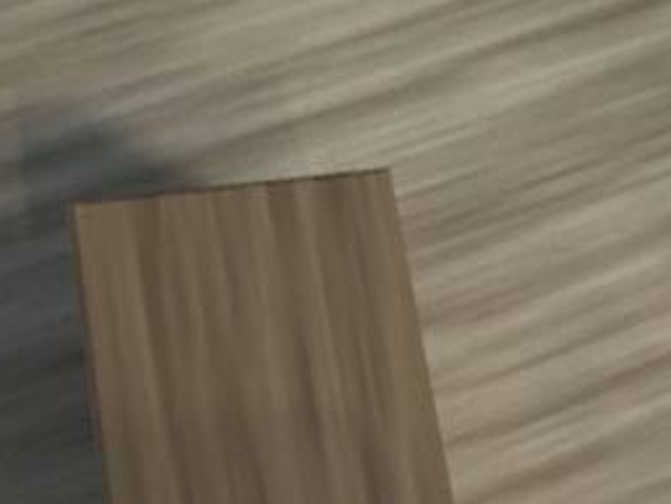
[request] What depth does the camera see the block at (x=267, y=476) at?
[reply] 20 centimetres
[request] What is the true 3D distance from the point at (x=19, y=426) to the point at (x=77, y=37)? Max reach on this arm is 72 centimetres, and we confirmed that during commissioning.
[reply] 9.1 centimetres
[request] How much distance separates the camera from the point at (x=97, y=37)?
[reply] 29.7 centimetres
